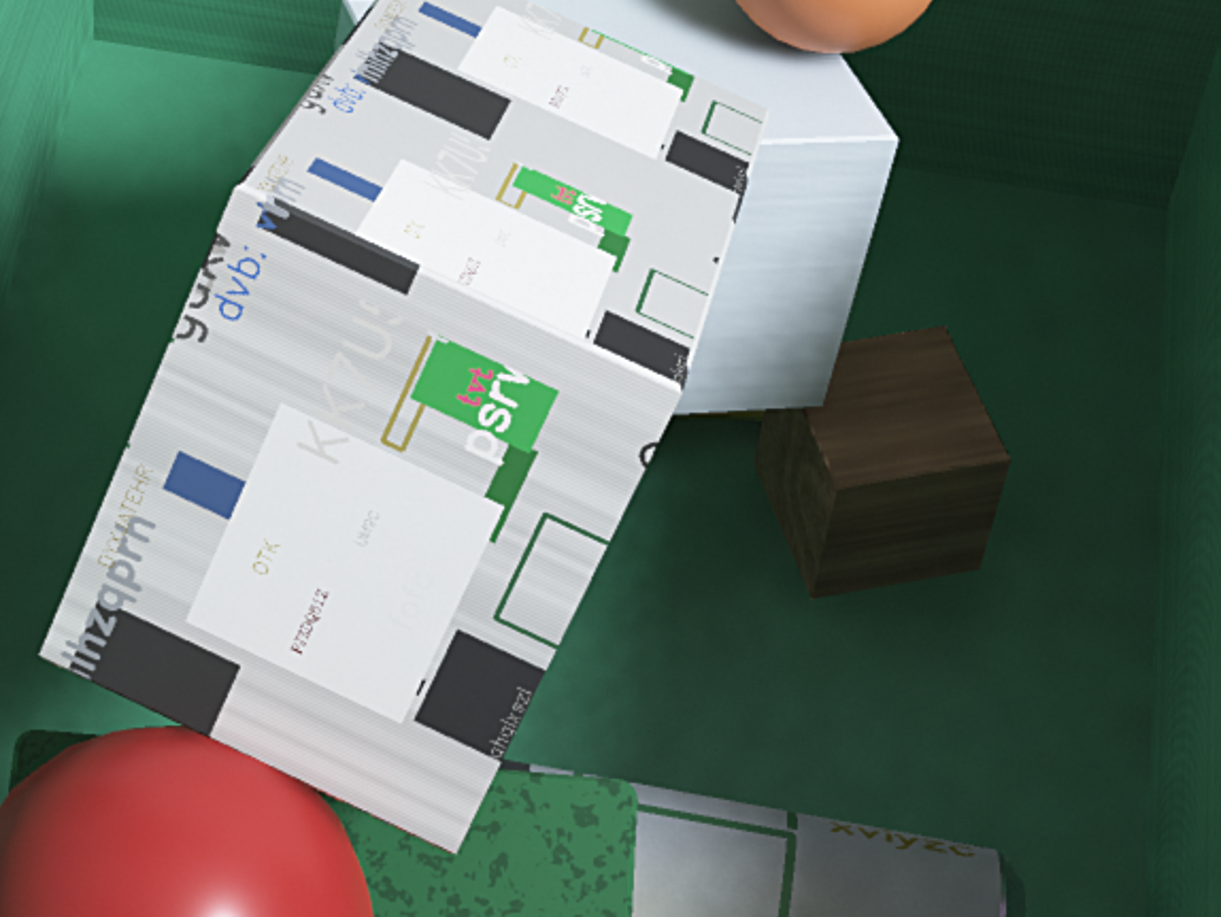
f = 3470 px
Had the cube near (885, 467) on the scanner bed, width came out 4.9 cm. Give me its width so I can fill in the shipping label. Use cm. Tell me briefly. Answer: 4.9 cm
